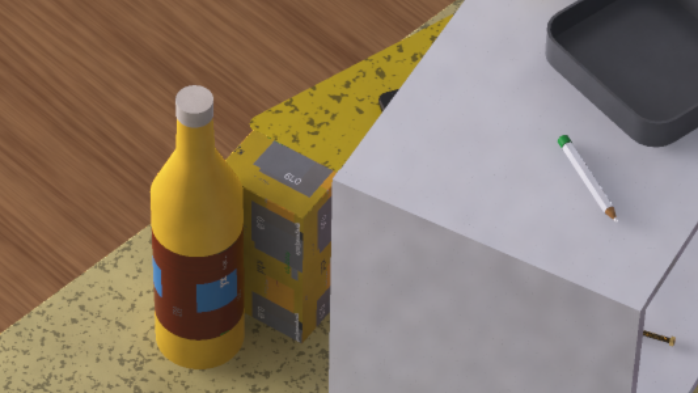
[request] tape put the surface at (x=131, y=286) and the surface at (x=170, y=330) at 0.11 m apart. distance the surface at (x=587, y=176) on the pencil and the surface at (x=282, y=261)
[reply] 0.56 m.
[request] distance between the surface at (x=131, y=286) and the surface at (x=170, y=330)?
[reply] 0.11 m.
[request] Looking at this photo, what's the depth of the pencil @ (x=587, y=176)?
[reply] 3.15 m.
